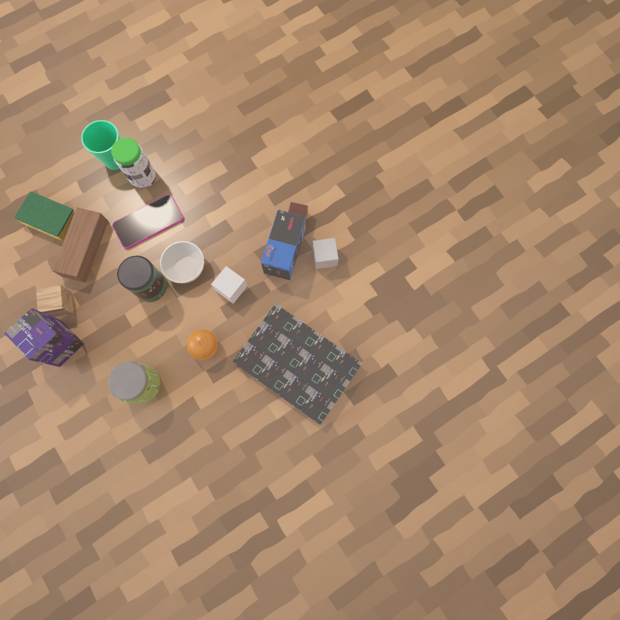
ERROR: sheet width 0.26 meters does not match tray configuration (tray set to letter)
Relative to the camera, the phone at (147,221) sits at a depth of 1.144 meters.
